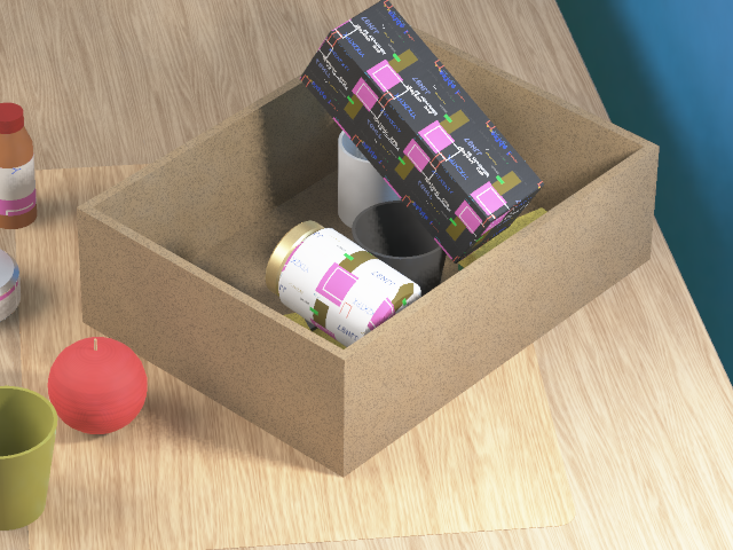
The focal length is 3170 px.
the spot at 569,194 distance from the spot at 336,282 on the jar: 0.3 metres
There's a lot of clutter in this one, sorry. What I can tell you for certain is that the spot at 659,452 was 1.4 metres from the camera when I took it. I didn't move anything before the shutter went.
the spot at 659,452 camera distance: 1.4 metres
